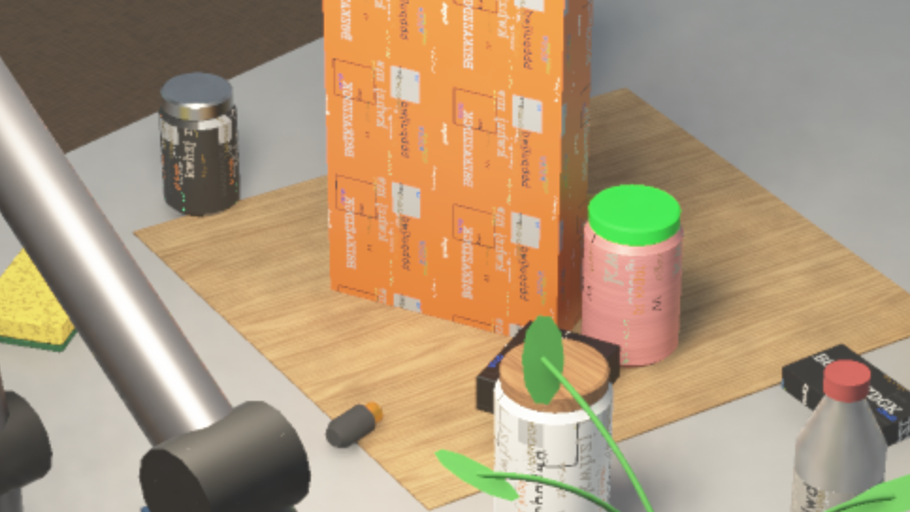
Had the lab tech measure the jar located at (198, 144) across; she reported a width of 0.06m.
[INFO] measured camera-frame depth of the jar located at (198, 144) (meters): 2.51
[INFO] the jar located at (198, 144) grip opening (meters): 0.06
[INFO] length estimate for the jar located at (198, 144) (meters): 0.11
